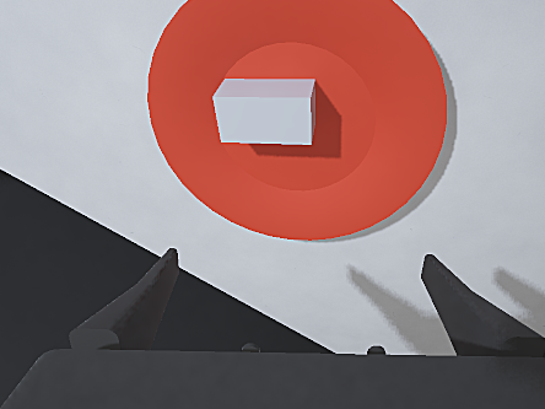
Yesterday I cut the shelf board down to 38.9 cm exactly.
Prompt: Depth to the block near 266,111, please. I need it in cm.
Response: 22.2 cm from the camera.

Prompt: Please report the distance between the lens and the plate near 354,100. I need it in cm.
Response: It's roughly 23.5 cm from the lens.

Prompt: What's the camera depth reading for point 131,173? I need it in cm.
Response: Looks like 30.9 cm.

